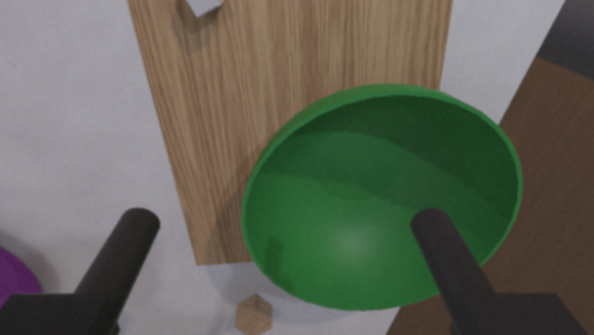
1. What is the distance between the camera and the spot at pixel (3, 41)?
Roughly 254 mm
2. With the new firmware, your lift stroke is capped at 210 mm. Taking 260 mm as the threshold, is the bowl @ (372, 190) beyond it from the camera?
Yes
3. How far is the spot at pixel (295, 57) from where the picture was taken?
Roughly 272 mm
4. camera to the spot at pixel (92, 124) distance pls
Roughly 294 mm
